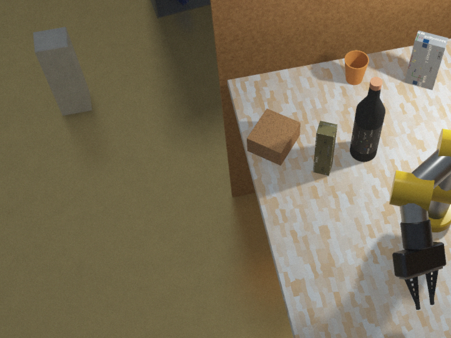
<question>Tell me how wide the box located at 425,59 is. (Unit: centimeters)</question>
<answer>around 8 centimetres</answer>
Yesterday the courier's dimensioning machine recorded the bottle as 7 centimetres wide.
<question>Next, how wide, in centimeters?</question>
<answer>7 centimetres</answer>
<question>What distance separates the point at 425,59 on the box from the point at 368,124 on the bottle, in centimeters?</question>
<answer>around 31 centimetres</answer>
